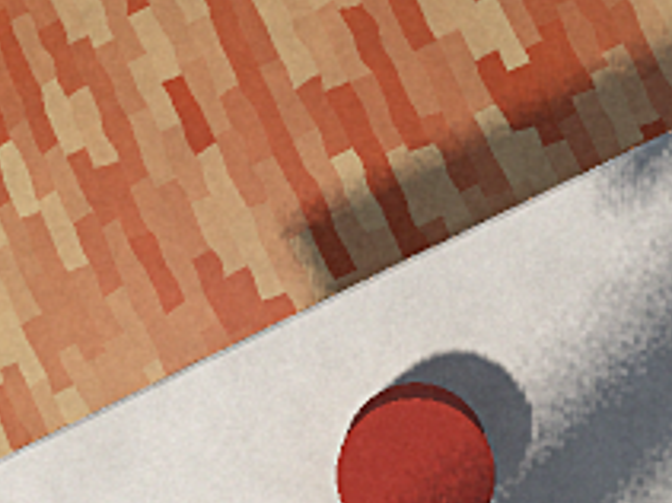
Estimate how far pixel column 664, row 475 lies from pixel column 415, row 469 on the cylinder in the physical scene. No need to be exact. They're about 4 inches apart.
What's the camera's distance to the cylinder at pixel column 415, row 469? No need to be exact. That's 14 inches.
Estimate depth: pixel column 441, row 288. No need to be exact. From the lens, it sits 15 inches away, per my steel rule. The stated value is 15 inches.
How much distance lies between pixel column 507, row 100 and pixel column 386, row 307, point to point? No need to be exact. I get 26 inches.
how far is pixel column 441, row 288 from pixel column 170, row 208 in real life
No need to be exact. 27 inches
